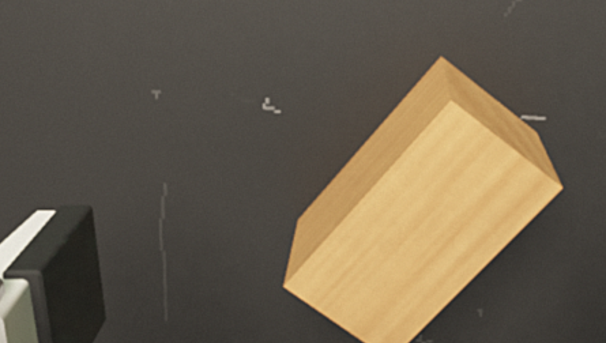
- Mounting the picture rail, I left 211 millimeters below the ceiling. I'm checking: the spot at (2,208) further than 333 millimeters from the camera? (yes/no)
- no
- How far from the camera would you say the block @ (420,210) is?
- 171 millimeters
